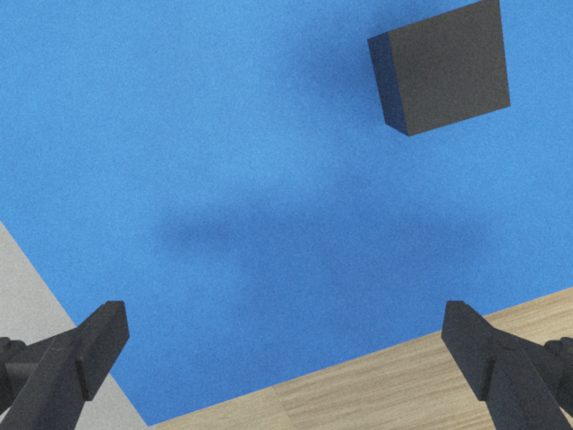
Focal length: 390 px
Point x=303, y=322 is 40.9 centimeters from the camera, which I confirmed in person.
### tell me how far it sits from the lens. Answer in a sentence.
The z-distance from the camera to point x=303, y=322 is 40.9 centimeters.

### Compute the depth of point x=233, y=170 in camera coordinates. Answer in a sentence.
The depth at point x=233, y=170 is 35.3 centimeters.

